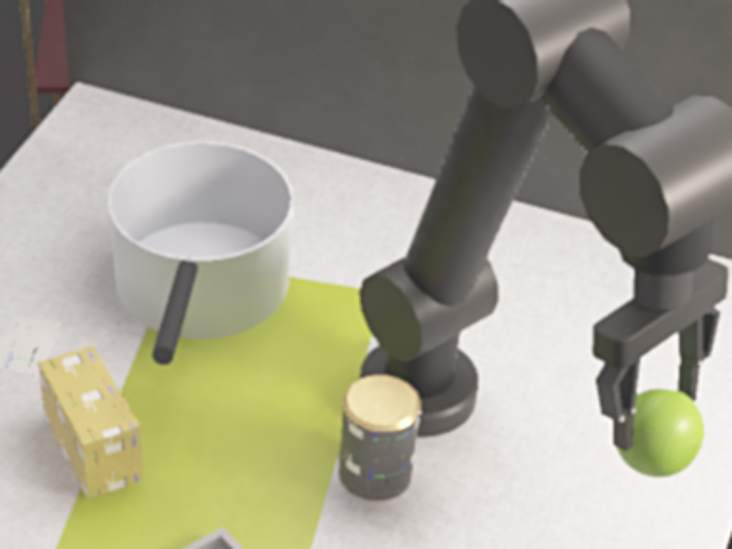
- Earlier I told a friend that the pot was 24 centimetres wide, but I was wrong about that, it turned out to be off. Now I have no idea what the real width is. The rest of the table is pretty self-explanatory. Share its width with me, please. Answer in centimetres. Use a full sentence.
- Edge to edge, the pot spans 19 centimetres.
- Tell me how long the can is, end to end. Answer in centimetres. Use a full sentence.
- The true length of the can, not its pixel size, is 12 centimetres.
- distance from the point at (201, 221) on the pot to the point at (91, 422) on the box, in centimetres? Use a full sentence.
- A straight line from the point at (201, 221) on the pot to the point at (91, 422) on the box would be 41 centimetres long.
